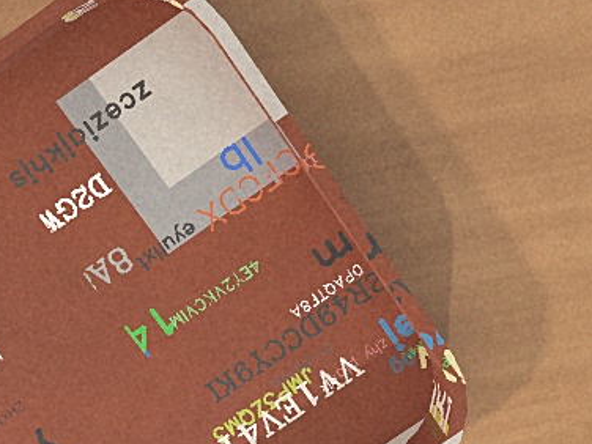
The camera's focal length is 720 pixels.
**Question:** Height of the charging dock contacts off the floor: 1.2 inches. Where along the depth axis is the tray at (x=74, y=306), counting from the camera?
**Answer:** 8.6 inches

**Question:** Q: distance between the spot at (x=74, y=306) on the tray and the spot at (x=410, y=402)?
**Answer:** 4.4 inches

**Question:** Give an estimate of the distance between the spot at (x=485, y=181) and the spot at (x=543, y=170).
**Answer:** 0.7 inches

